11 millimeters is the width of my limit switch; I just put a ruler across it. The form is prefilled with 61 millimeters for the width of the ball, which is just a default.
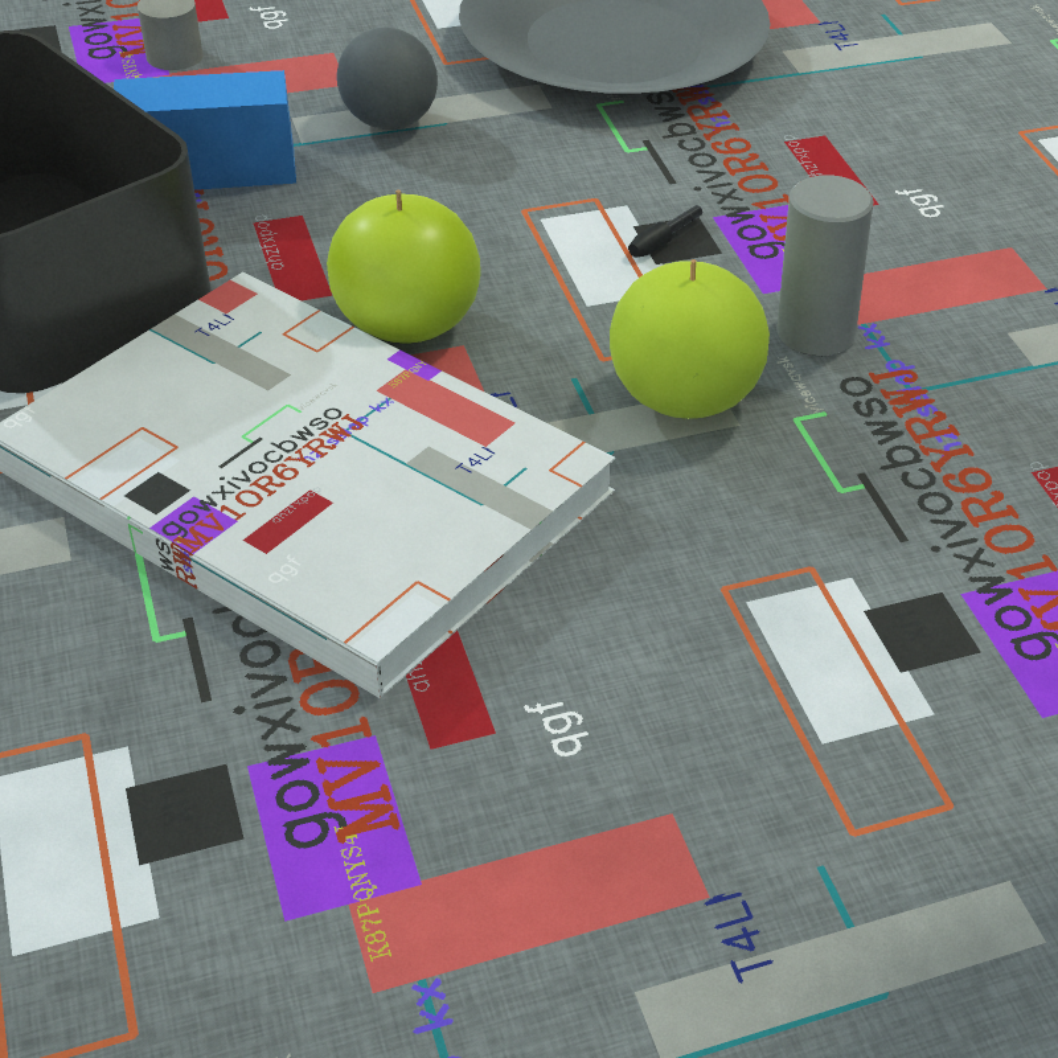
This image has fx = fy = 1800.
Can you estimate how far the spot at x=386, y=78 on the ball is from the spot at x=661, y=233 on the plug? 184 millimeters.
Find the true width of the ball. 55 millimeters.
